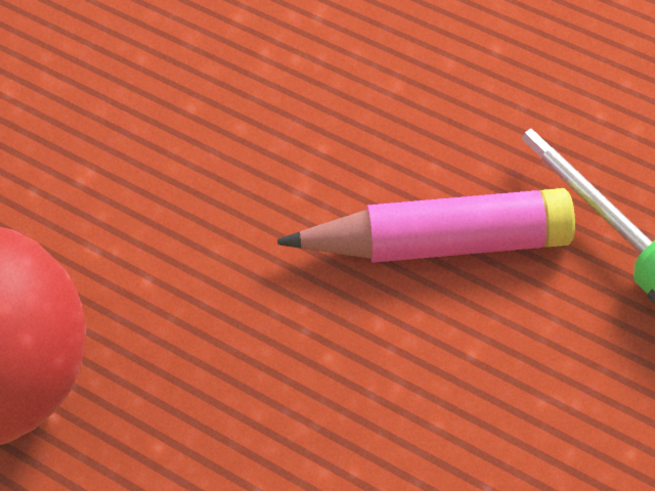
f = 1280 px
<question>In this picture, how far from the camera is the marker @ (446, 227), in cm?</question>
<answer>Close to 39 cm.</answer>
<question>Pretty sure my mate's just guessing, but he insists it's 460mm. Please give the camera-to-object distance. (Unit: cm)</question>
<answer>I'd say 39 cm.</answer>
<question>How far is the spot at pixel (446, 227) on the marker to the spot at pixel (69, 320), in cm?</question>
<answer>Just about 11.8 cm.</answer>
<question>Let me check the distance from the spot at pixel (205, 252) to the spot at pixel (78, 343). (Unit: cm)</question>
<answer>About 6.6 cm, straight-line.</answer>
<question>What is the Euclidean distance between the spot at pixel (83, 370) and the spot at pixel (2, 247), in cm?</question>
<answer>5.6 cm</answer>
